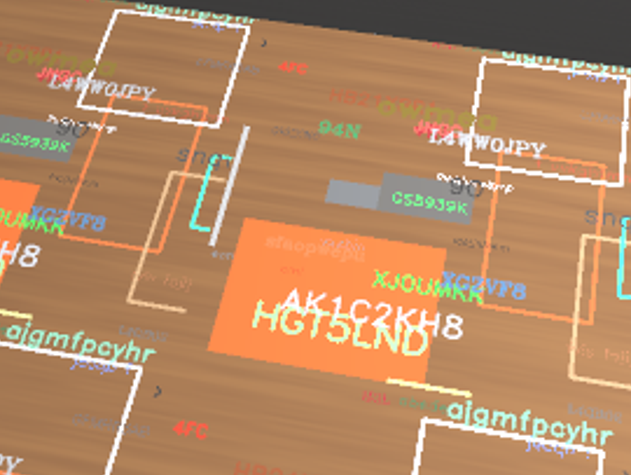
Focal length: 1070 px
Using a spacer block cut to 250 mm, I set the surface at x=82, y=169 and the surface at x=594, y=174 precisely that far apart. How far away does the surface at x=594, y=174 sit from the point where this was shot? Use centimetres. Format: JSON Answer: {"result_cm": 51.2}
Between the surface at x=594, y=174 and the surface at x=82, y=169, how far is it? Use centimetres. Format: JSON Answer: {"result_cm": 25}
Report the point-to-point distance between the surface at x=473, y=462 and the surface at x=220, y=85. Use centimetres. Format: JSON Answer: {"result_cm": 23.2}
